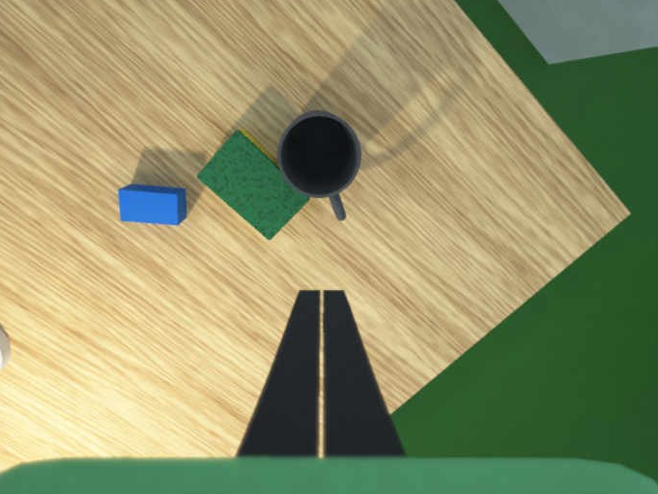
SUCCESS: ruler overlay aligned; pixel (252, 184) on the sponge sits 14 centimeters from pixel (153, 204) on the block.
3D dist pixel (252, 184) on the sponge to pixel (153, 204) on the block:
14 centimeters
